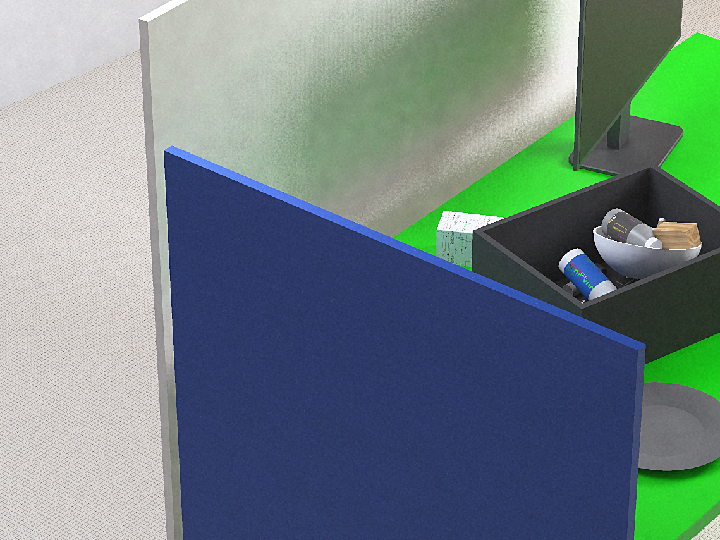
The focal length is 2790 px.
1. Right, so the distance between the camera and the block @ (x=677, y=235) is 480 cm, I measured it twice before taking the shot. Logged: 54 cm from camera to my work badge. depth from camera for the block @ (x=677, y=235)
480 cm
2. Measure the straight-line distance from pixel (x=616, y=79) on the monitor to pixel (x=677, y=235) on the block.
Roughly 50 cm
